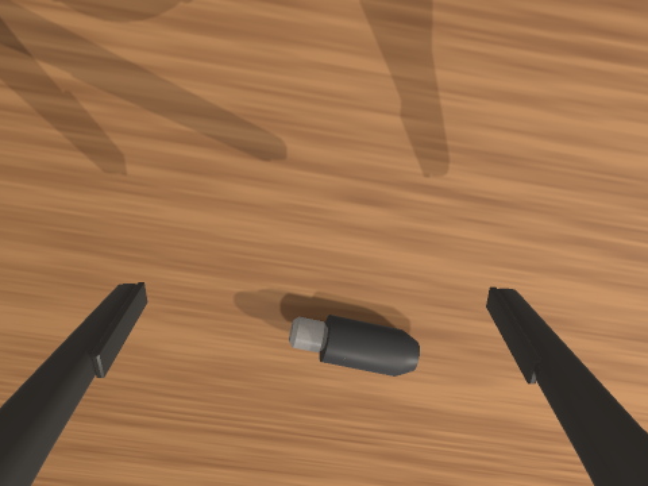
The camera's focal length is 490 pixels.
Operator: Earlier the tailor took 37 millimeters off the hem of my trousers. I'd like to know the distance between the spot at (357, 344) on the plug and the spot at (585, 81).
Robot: It's about 121 millimeters.
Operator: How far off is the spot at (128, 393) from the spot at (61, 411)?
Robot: It's about 127 millimeters.
